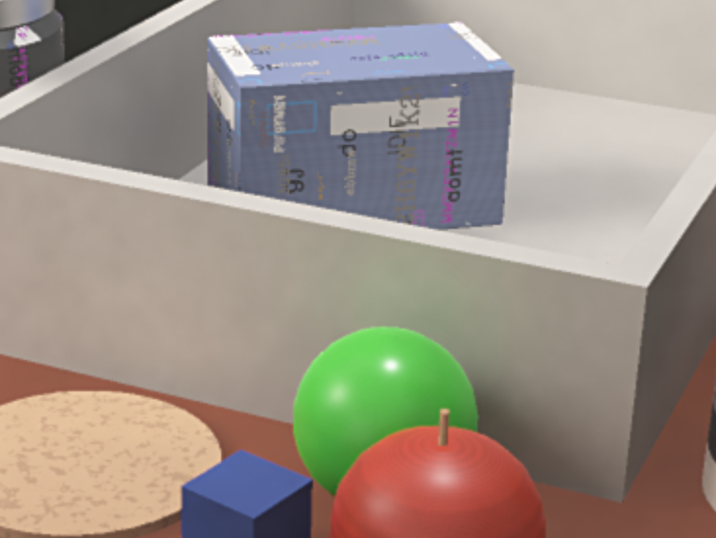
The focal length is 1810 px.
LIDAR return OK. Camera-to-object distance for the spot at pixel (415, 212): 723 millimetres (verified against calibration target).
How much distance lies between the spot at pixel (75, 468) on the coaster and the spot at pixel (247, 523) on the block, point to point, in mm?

Straight line: 84 millimetres.

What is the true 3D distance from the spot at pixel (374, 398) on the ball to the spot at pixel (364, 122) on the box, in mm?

It comes to 212 millimetres.

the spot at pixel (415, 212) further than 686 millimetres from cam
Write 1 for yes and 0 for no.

1

